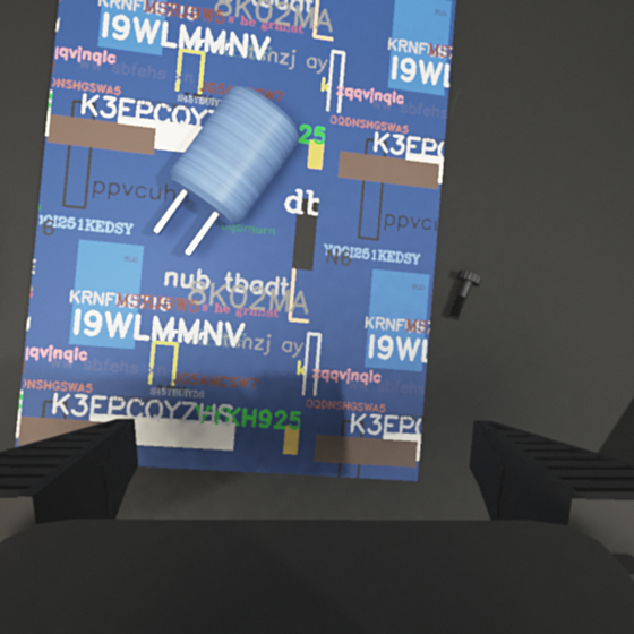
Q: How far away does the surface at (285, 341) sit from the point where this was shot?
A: 215 mm
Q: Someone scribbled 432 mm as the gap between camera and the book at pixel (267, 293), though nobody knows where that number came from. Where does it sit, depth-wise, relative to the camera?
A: 215 mm
